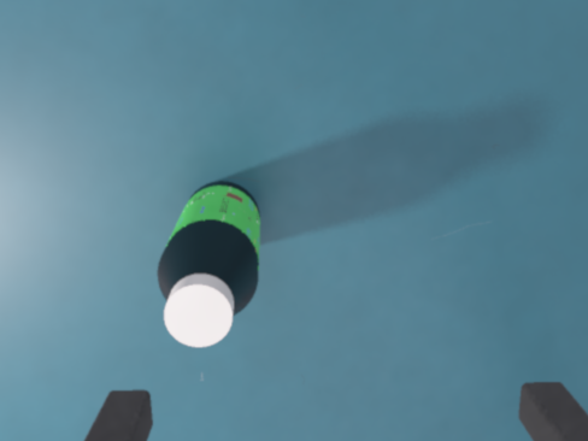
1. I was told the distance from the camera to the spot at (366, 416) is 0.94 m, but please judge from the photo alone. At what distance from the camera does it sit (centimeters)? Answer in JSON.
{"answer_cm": 46.2}
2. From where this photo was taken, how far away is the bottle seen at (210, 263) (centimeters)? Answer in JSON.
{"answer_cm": 28}
